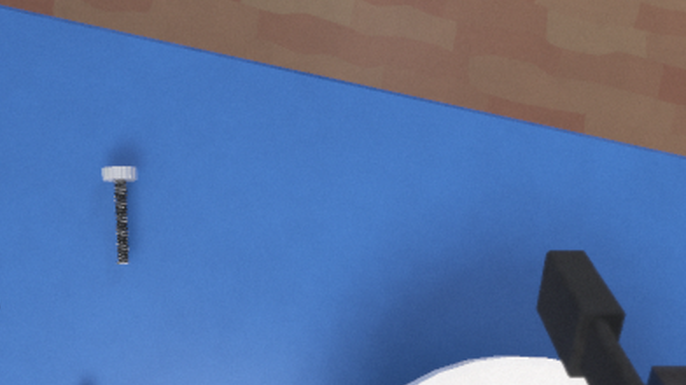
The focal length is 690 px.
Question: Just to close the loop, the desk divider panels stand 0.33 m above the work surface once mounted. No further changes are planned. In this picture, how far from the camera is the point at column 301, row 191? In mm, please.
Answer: 311

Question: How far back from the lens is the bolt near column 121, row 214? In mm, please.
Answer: 294

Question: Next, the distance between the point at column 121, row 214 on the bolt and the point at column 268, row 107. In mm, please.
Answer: 80

